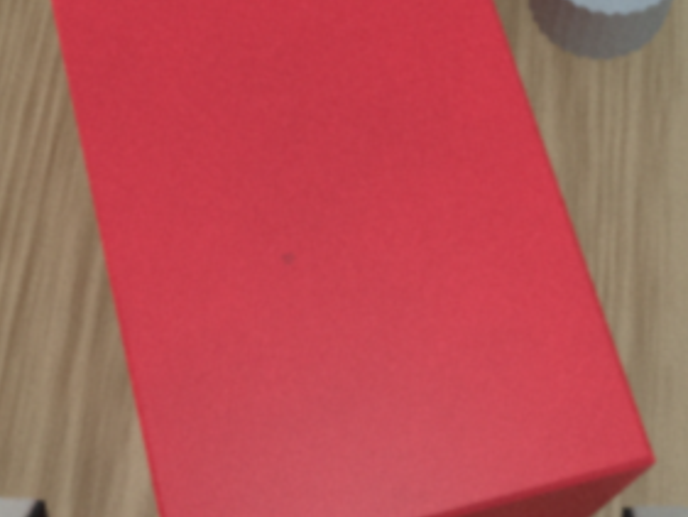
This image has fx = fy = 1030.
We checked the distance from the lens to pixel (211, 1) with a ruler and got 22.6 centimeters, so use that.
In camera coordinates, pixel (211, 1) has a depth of 22.6 centimeters.
